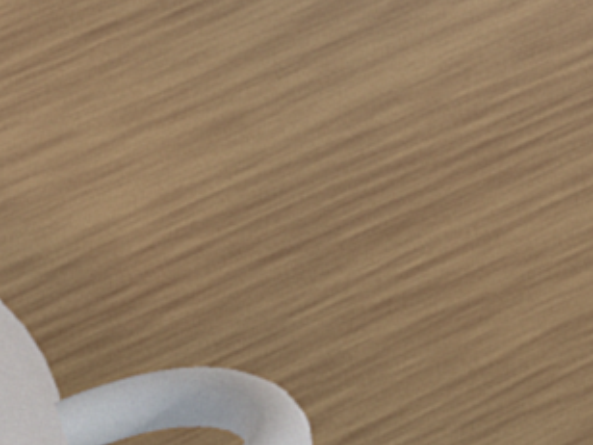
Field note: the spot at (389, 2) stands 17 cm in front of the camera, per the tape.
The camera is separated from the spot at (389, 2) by 17 cm.
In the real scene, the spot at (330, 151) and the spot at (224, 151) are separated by 1.6 cm, point to point.
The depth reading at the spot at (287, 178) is 17 cm.
